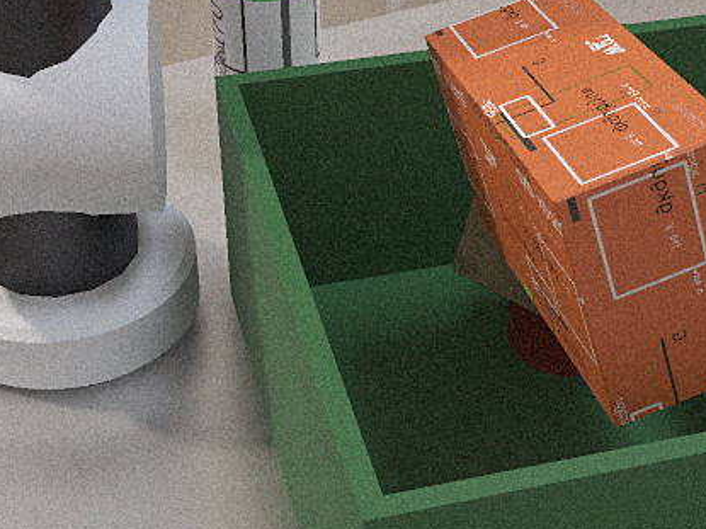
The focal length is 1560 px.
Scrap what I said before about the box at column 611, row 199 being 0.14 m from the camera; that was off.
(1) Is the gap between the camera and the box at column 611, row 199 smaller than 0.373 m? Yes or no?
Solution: no
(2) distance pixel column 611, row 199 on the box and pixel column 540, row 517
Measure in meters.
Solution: About 0.103 m apart.
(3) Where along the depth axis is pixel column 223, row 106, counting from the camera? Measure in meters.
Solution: It's roughly 0.653 m from the lens.
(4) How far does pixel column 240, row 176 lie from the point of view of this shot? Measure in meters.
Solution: Depth: 0.633 m.
